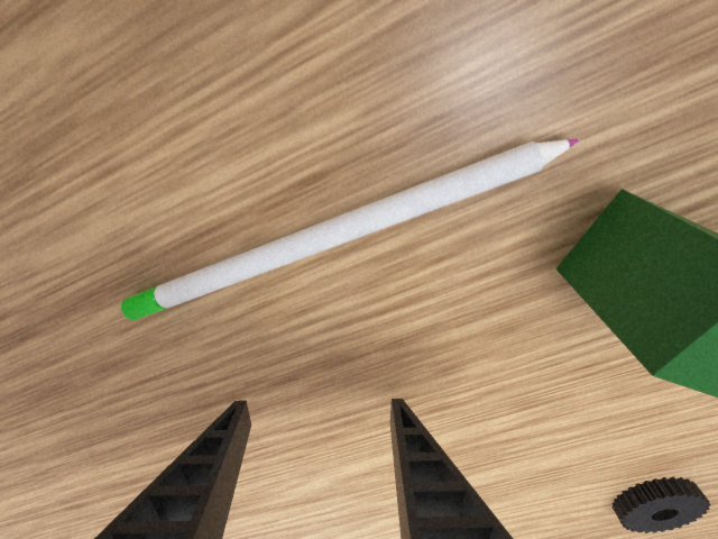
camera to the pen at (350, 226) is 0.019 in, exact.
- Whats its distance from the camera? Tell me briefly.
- Roughly 3.7 in. The 0.019 in figure must have the wrong number or unit.
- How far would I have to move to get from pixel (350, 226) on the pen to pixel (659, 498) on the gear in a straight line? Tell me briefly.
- ~8.2 in
